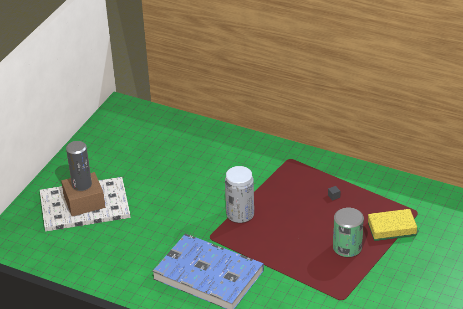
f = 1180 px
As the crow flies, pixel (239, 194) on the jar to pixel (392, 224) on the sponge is 0.4m.
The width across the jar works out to 0.07m.
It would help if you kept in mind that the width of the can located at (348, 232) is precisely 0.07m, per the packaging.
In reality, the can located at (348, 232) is 0.07m wide.
